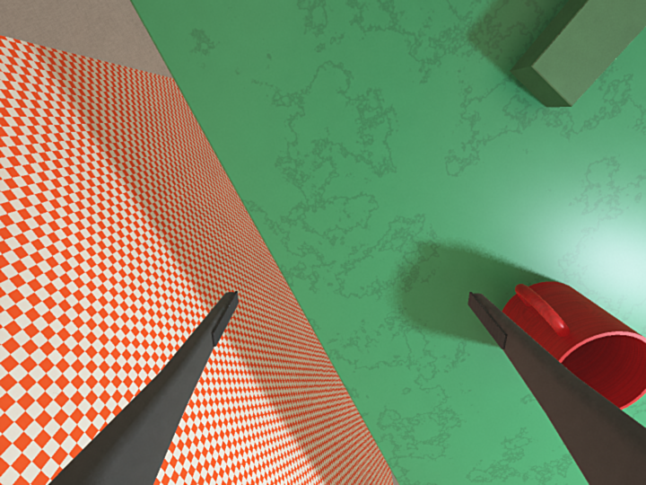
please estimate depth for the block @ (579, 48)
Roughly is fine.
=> 0.25 metres
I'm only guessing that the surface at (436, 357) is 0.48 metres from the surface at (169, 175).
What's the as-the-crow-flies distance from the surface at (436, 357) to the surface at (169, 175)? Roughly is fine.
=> 0.51 metres
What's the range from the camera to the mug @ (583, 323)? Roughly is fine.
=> 0.29 metres
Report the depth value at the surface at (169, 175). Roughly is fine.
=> 0.6 metres
